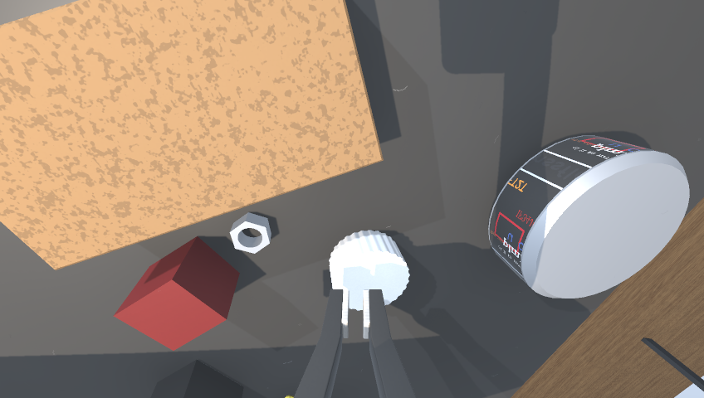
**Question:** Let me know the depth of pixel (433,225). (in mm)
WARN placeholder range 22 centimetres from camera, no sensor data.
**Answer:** 152

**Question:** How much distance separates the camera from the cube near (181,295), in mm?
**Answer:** 109

